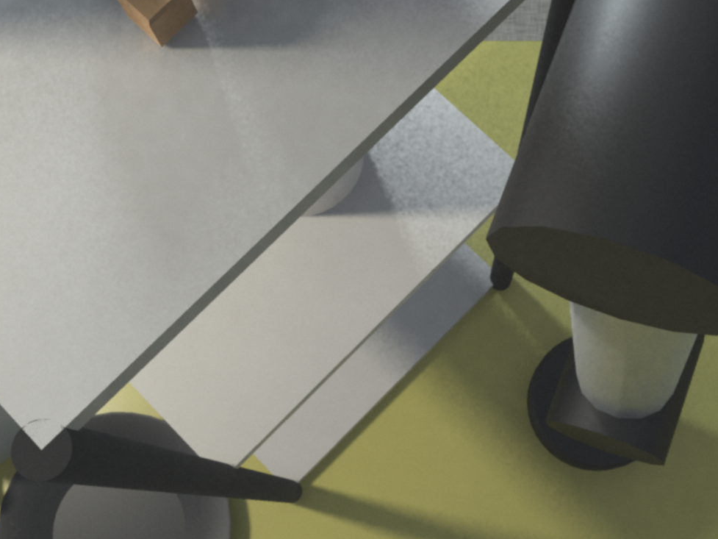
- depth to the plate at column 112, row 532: 947 millimetres
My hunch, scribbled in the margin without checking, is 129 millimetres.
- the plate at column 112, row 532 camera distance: 947 millimetres
